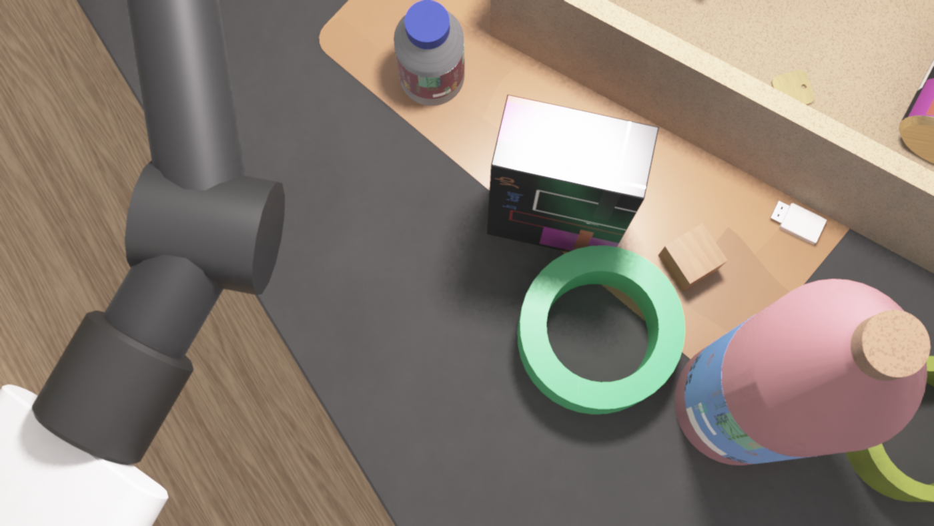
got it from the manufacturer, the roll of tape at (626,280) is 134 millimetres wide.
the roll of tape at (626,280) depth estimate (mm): 924
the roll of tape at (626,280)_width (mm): 134
